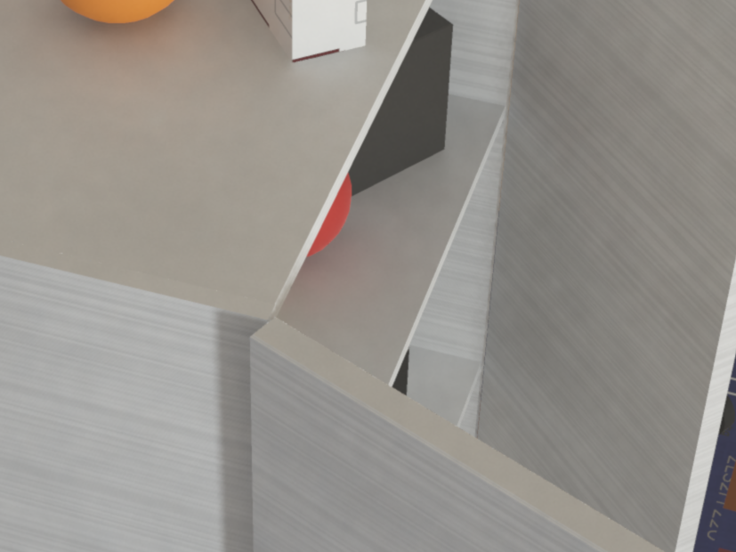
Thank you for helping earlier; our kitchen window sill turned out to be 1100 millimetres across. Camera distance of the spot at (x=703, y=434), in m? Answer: about 1.121 m
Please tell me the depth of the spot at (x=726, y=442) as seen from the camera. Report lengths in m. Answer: about 1.593 m
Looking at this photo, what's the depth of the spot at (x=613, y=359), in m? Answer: about 1.178 m
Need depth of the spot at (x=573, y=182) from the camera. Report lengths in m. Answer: about 1.152 m
